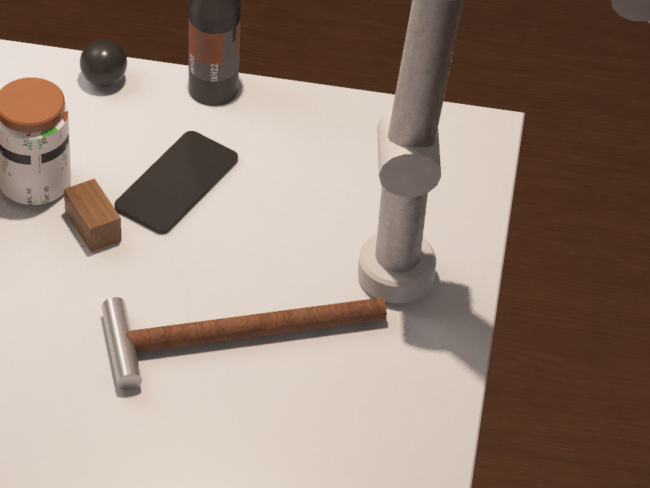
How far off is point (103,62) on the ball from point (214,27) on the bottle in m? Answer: 0.15
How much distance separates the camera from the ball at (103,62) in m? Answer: 2.8
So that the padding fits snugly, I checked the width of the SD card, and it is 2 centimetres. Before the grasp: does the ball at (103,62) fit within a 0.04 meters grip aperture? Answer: no
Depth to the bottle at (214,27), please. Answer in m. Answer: 2.73
